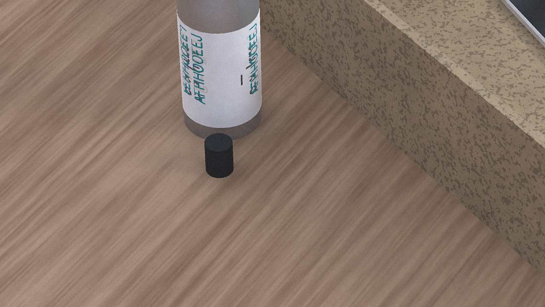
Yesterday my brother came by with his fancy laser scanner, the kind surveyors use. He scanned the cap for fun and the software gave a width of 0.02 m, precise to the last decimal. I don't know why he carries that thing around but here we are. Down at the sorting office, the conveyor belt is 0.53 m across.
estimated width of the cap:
0.02 m
